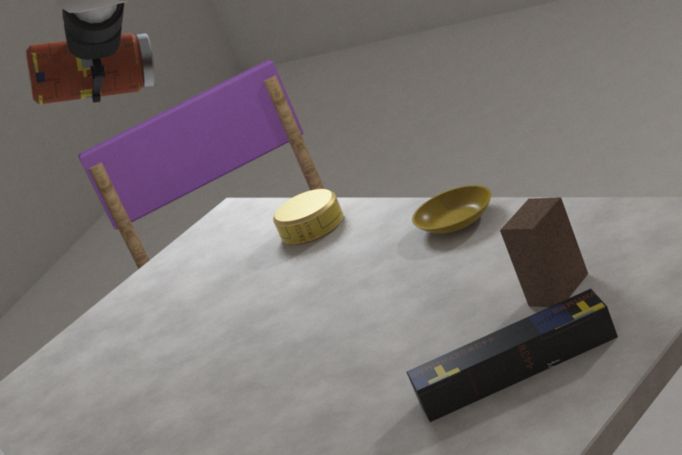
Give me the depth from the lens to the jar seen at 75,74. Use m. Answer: 1.74
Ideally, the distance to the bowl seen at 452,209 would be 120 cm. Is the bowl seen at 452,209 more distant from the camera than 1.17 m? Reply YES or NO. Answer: YES
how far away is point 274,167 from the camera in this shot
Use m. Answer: 4.88
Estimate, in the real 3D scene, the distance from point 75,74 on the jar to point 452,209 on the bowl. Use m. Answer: 0.47
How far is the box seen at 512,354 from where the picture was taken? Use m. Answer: 1.37
